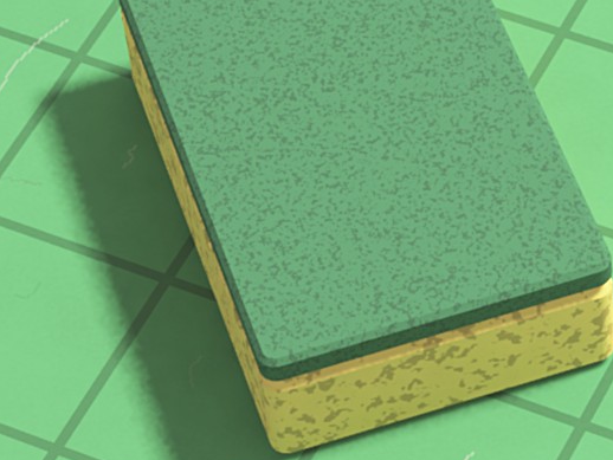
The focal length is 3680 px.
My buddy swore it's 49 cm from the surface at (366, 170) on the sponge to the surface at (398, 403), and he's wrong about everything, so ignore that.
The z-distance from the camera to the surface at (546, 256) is 62.1 cm.
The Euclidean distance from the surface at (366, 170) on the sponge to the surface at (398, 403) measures 4.1 cm.
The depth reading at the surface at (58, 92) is 69 cm.
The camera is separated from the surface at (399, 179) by 63.4 cm.
